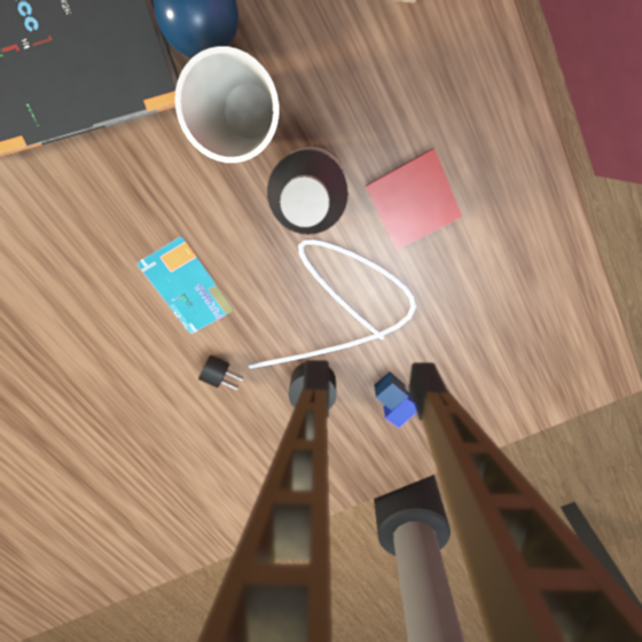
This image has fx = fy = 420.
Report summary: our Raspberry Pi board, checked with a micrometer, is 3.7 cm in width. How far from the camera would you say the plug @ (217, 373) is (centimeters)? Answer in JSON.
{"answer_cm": 42.5}
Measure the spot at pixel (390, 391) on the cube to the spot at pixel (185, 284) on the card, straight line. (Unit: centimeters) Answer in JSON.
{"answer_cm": 23}
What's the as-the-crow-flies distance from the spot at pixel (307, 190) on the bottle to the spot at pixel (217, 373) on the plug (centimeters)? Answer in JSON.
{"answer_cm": 23.3}
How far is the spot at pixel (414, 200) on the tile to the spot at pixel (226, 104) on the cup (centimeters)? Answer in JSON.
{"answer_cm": 17.4}
